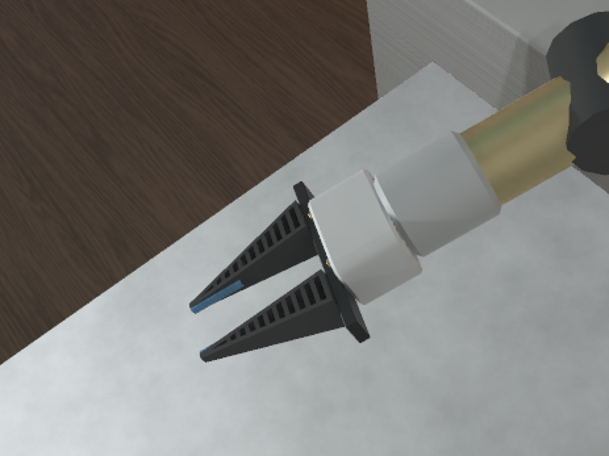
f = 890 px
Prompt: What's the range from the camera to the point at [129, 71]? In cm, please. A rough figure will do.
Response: 235 cm

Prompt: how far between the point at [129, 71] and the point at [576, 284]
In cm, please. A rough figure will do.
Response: 172 cm

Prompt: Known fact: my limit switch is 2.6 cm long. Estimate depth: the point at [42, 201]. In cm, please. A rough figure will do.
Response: 215 cm

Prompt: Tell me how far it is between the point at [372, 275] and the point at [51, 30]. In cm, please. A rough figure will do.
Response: 226 cm

